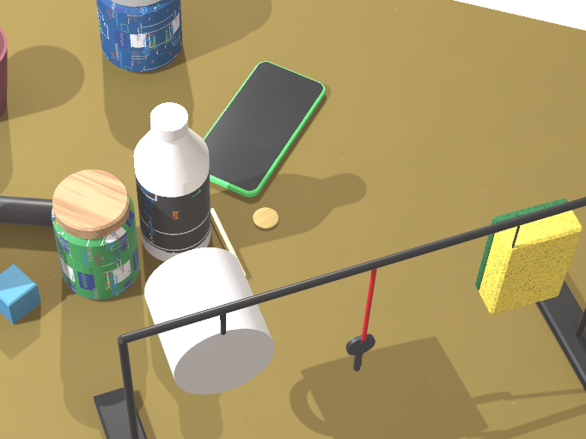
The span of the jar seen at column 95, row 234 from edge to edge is 7 centimetres.
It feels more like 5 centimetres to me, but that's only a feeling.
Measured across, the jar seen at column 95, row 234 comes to 7 centimetres.
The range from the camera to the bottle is 110 centimetres.
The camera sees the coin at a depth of 121 centimetres.
